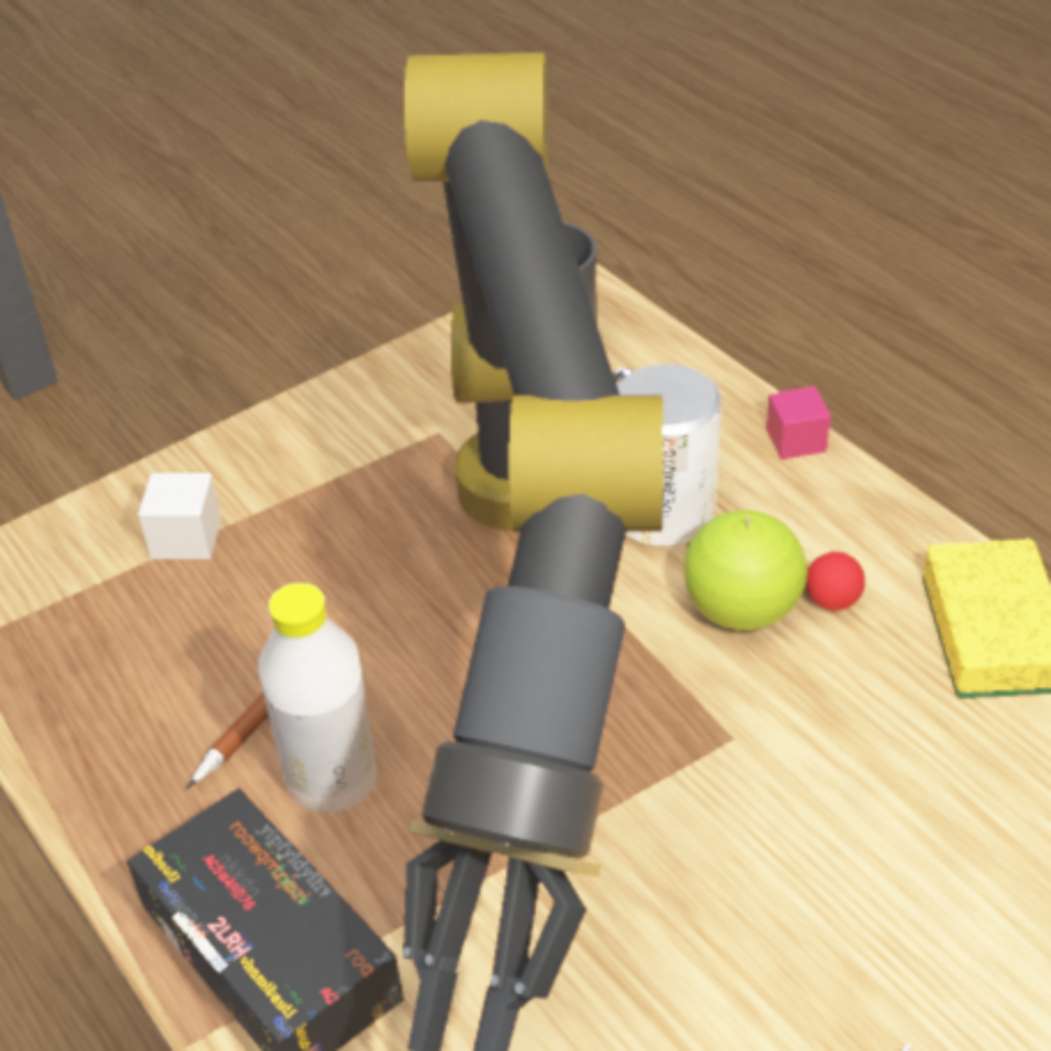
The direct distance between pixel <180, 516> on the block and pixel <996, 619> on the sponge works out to 55 centimetres.
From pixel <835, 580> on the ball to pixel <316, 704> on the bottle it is 36 centimetres.
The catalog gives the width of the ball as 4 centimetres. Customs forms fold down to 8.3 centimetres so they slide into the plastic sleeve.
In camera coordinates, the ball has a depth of 110.3 centimetres.
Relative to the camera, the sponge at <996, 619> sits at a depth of 107.2 centimetres.
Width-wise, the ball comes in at 4 centimetres.
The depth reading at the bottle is 95.8 centimetres.
